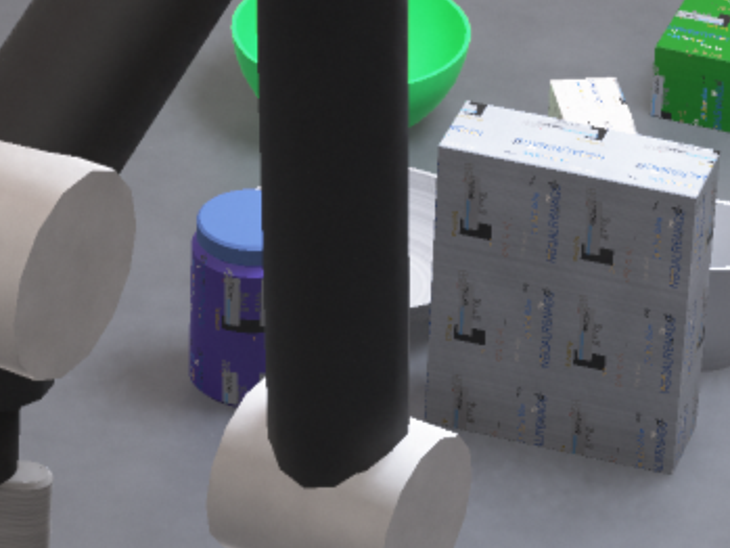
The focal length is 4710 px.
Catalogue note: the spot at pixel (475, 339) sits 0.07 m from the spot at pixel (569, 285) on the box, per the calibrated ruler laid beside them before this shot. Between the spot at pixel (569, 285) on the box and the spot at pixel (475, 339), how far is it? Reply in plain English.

Straight line: 0.07 m.

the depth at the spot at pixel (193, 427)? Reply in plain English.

2.62 m from the camera.

